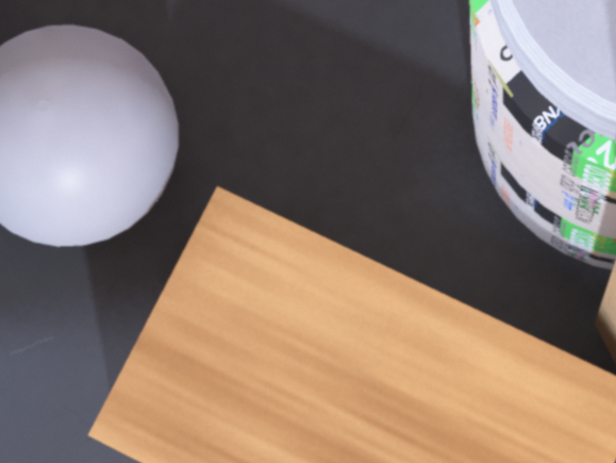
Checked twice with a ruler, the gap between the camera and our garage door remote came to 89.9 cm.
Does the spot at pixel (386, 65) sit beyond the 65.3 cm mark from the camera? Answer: no
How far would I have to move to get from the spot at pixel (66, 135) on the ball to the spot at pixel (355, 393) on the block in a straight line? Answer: Straight line: 7.4 cm.
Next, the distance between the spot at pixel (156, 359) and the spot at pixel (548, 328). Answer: About 8.4 cm apart.
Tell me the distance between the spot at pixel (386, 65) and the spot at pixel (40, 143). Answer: They're about 8.3 cm apart.
